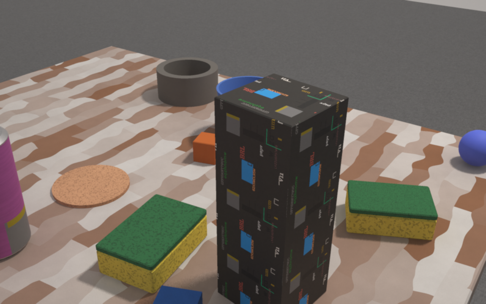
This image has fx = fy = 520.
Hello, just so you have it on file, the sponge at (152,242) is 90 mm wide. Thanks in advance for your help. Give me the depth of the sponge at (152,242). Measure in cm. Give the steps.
Physical size ≈ 9.0 cm (given)
Endpoints: (127, 217), (179, 265)
Apparent size = sqrt((179 - 127)^2 + (265 - 217)^2) = 71 px
Distance from the camera = focal length * physical size / apparent size = 520 * 9.0 / 71 = 65.9 cm
